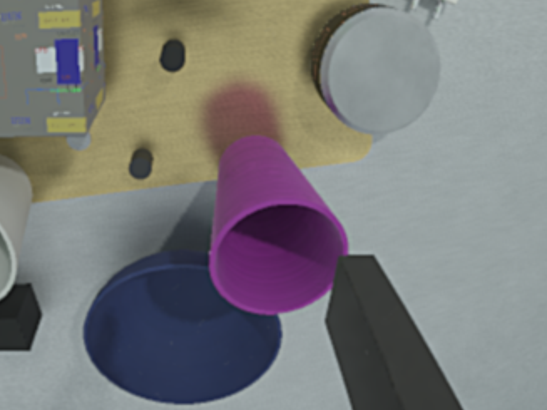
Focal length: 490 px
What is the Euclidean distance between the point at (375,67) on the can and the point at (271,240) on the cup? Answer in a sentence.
The direct distance between the point at (375,67) on the can and the point at (271,240) on the cup works out to 13.1 cm.
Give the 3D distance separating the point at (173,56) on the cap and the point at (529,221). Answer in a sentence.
The Euclidean distance from the point at (173,56) on the cap to the point at (529,221) measures 35.8 cm.
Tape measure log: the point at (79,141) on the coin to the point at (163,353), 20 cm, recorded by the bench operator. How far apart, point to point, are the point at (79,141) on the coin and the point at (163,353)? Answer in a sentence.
In the real scene, the point at (79,141) on the coin and the point at (163,353) are separated by 20 cm, point to point.
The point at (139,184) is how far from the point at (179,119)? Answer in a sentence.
The vector from the point at (179,119) to the point at (139,184) has a length of 5.9 cm.
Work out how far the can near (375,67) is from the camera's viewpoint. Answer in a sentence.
Seen from the camera, the can near (375,67) lies at a depth of 29.7 cm.
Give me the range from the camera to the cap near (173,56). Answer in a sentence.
The range from the camera to the cap near (173,56) is 27.8 cm.
